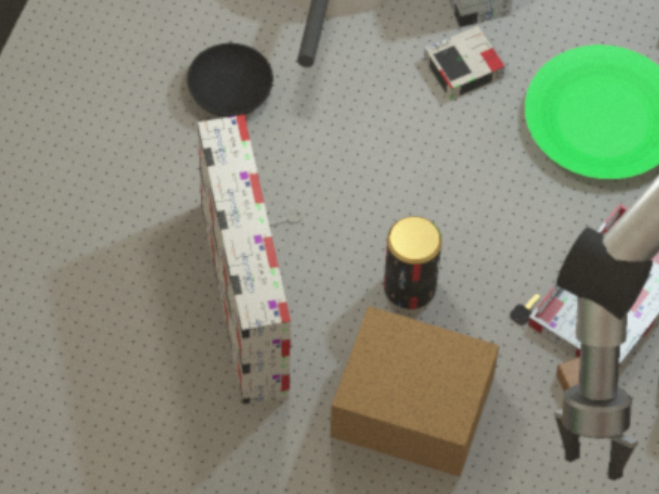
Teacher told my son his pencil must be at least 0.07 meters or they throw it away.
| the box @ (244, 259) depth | 3.04 meters |
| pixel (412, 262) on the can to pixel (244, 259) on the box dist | 0.22 meters |
